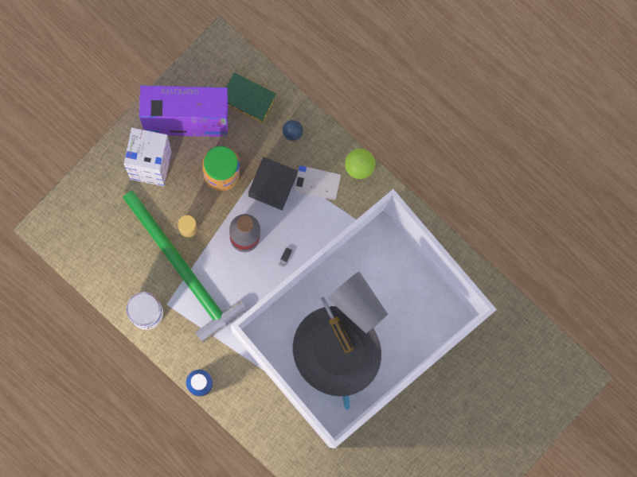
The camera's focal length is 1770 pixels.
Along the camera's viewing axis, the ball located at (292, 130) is 11.6 ft out.
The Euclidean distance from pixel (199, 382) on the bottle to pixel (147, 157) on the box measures 1.5 ft.
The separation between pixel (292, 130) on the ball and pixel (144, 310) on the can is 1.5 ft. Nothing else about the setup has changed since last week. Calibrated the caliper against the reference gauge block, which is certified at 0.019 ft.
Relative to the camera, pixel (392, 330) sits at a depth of 11.3 ft.
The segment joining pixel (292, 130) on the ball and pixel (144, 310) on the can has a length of 1.5 ft.
